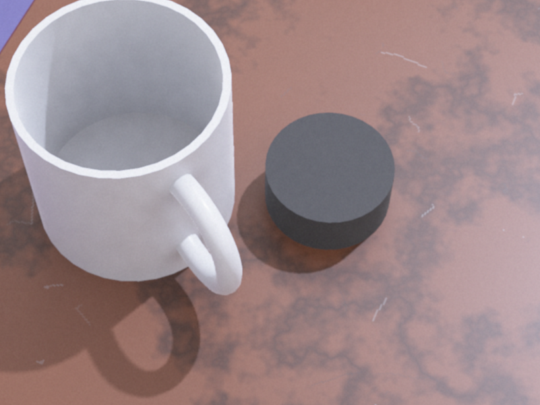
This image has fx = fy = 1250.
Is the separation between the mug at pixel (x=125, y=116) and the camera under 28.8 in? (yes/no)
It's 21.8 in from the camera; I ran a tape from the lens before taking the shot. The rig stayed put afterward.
yes
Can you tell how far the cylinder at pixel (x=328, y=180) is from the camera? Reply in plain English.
The camera is 20.3 in from the cylinder at pixel (x=328, y=180).
